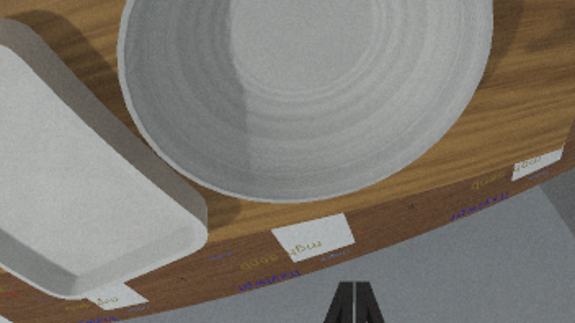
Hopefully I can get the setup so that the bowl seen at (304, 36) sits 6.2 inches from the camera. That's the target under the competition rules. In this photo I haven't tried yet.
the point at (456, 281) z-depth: 22.7 inches.
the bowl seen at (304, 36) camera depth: 8.1 inches.
